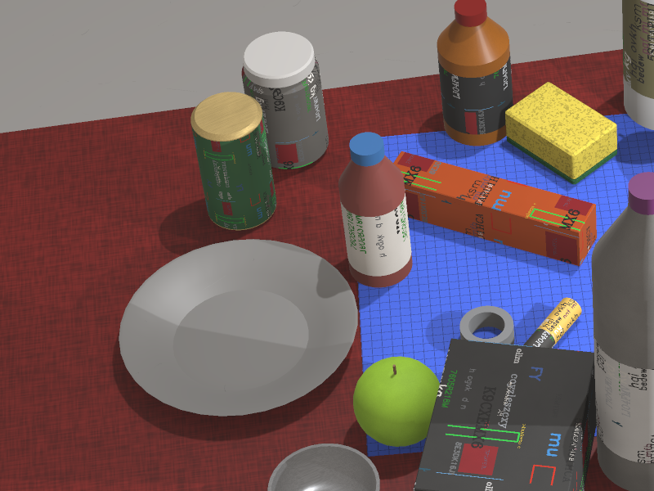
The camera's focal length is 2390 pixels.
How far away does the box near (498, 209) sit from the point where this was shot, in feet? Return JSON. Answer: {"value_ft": 7.1}
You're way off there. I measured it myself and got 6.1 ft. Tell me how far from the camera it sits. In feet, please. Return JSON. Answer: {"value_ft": 6.1}
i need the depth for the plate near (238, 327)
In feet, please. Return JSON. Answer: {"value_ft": 6.1}
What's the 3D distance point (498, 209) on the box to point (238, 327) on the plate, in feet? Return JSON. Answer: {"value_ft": 0.7}
